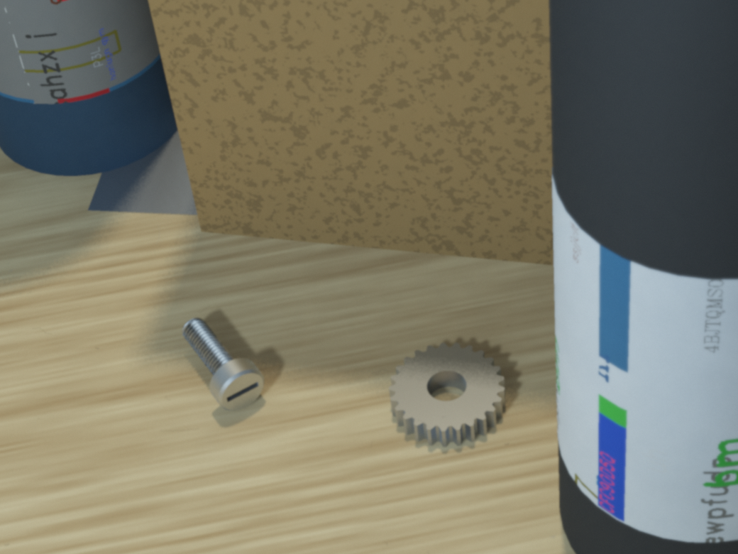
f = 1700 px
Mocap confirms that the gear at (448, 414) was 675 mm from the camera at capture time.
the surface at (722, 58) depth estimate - 431 mm
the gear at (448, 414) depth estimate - 675 mm
